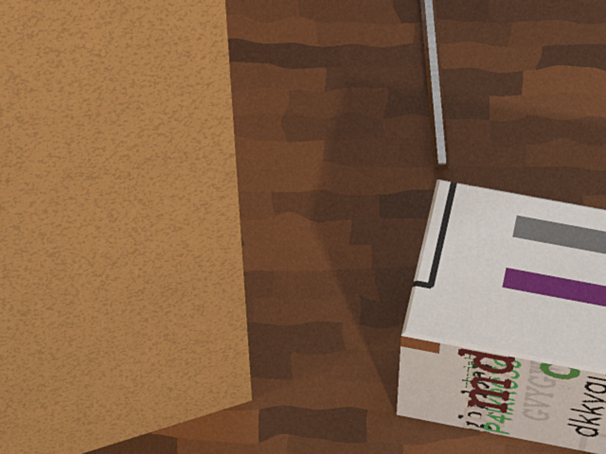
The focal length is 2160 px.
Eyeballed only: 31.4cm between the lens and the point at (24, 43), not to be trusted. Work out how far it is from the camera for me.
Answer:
Approx. 38.8cm
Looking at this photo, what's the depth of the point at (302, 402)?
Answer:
Approx. 53.2cm
